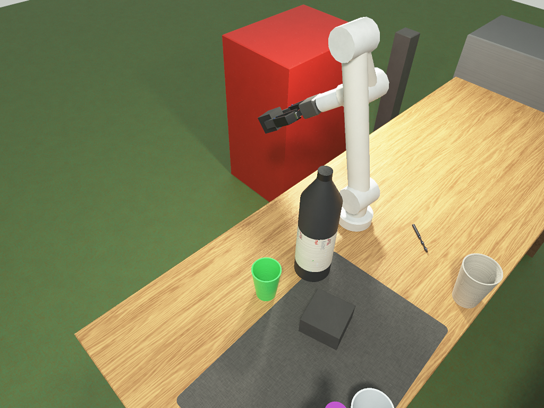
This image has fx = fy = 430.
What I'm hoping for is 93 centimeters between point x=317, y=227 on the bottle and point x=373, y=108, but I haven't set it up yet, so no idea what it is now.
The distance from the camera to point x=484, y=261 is 95 centimeters.
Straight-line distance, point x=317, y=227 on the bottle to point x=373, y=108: 223 centimeters.
